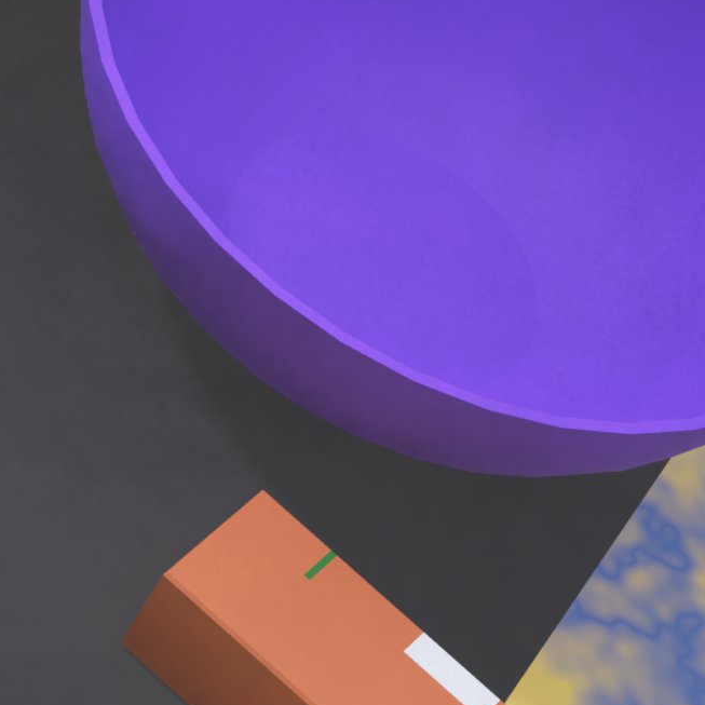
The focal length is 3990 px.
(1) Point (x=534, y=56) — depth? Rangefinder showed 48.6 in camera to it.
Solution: 48.6 in
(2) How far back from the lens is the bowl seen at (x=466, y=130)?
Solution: about 48.4 in
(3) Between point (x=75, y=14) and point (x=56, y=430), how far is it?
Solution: about 6.4 in
